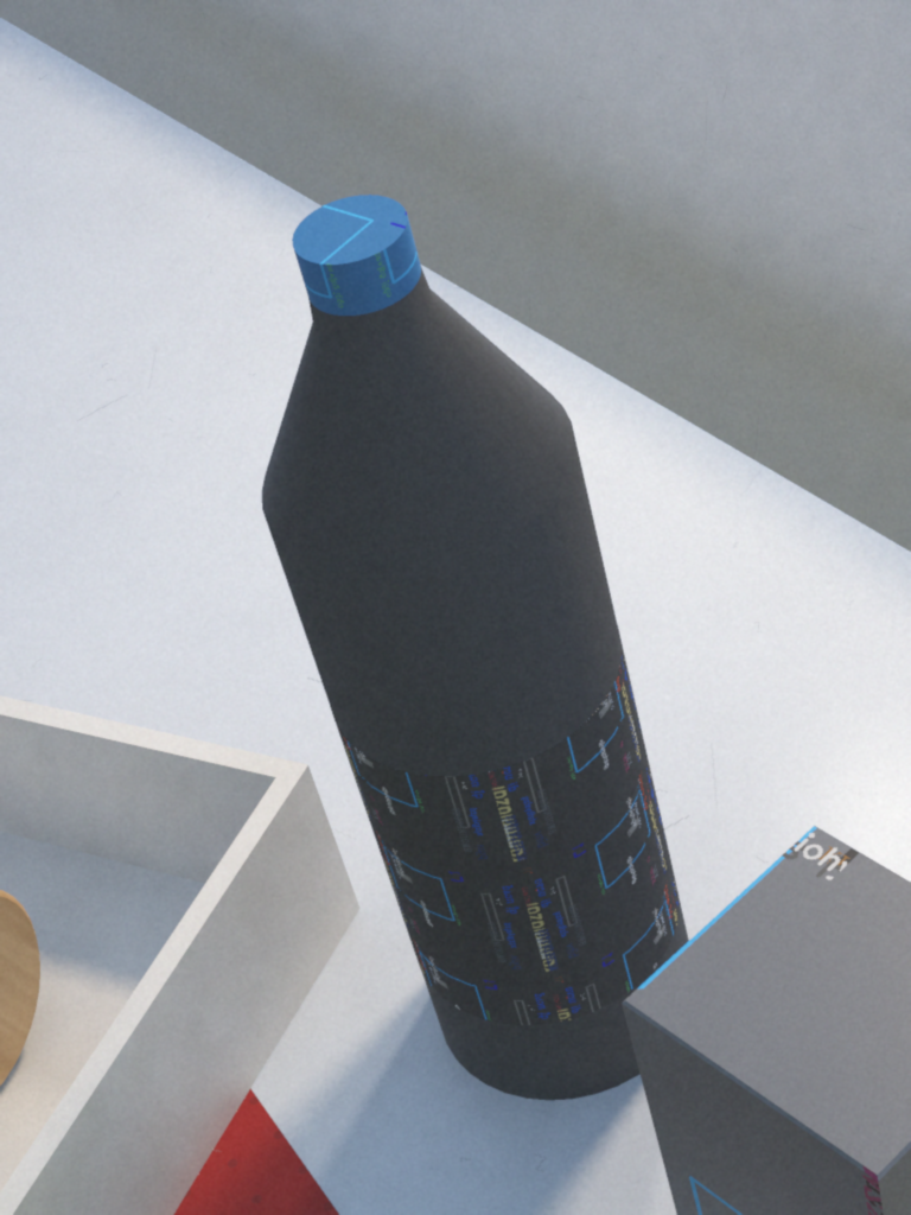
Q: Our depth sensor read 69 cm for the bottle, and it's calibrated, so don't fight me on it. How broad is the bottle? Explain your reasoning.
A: Depth = 69.0 cm (from the question)
Endpoints: (327, 695), (610, 597)
Apparent size = √((610 − 327)² + (695 − 597)²) = 299 px
Focal length ≈ 2440 px
Actual size = depth × apparent size ÷ focal length = 69.0 × 299 ÷ 2440 = 8.5 cm
